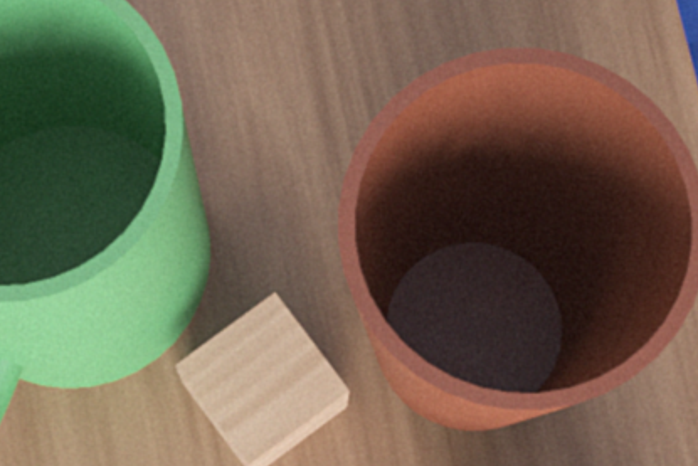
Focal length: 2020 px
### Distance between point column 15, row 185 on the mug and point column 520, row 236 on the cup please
119 millimeters

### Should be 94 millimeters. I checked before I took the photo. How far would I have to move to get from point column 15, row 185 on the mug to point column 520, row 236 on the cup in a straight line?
94 millimeters

